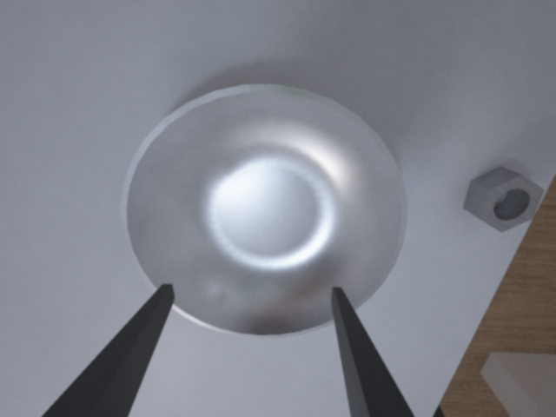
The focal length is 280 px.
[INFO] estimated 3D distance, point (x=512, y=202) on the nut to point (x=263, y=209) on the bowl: 155 millimeters
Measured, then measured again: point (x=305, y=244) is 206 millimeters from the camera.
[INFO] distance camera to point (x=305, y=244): 206 millimeters
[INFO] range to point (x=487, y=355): 1352 millimeters
